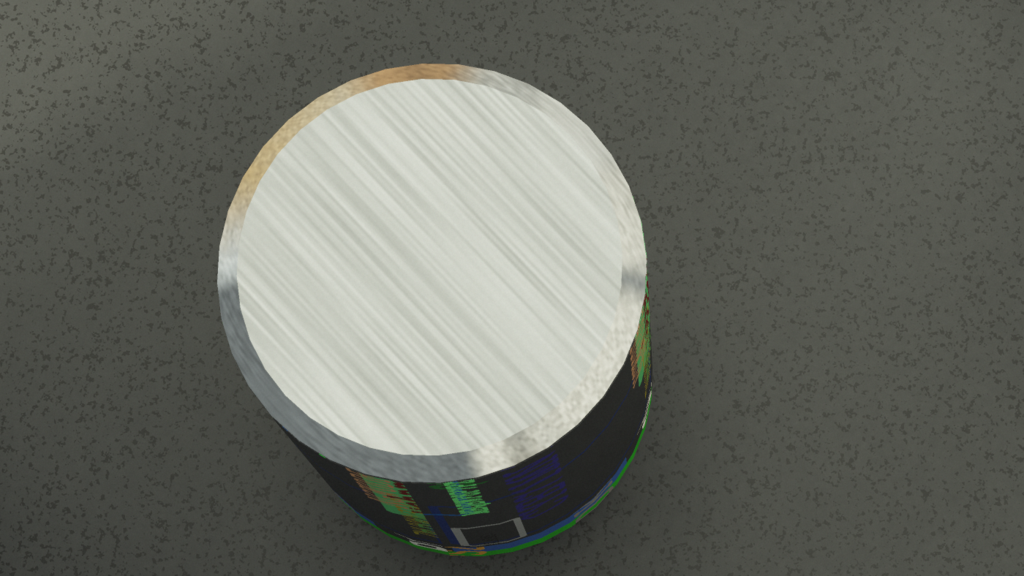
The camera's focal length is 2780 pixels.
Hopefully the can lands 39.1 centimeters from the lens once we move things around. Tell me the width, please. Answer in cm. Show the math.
Distance from the camera: about 47.4 cm
Edges: (290, 439), (617, 167)
Size in the image = sqrt((617 - 290)^2 + (439 - 167)^2) = 425 px
Physical size = distance from the camera * size in the image / focal length = 47.4 * 425 / 2780 = 7.2 cm
